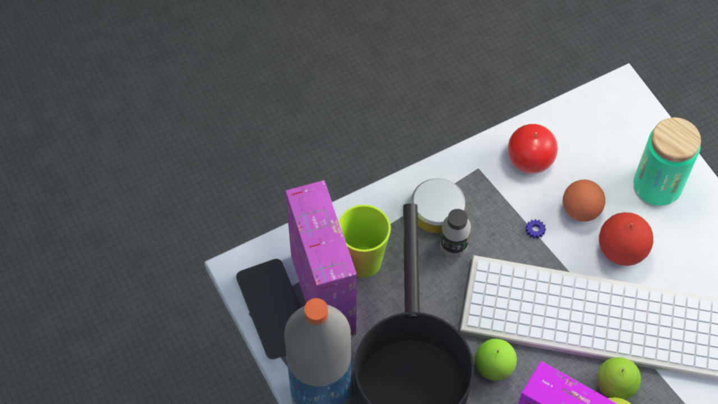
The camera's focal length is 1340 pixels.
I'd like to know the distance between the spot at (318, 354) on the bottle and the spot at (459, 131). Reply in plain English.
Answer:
Roughly 5 feet in a straight line.
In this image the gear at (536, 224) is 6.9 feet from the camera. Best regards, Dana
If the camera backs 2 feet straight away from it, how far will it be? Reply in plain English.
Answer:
That comes to 8.9 feet.
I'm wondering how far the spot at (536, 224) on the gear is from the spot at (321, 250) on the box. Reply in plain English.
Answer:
It comes to 1.4 feet.
